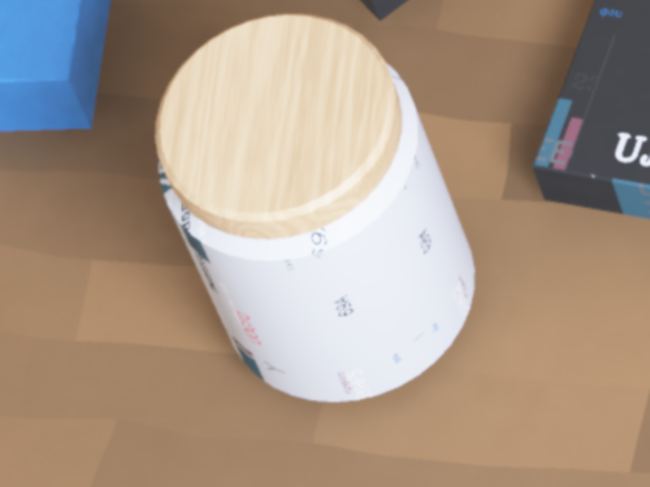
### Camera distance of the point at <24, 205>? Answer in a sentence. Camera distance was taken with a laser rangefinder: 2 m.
In camera coordinates, the point at <24, 205> has a depth of 2 m.

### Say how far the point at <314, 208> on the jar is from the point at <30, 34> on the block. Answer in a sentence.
From the point at <314, 208> on the jar to the point at <30, 34> on the block it is 0.2 m.

